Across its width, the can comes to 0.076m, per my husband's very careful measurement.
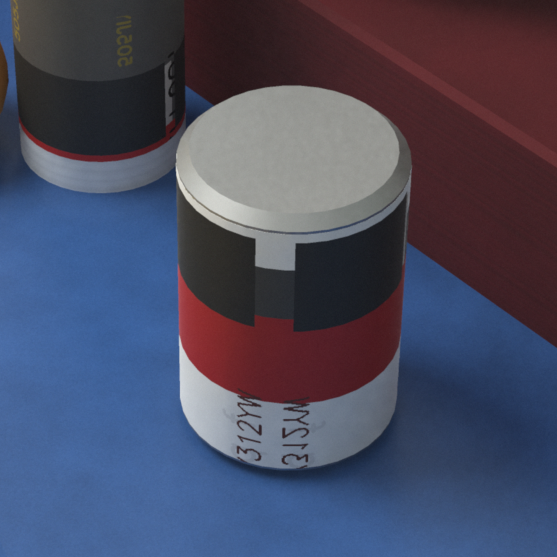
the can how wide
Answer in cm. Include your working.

Real size = 7.6 cm (from the question)
No estimate is needed, so the answer is 7.6 cm.
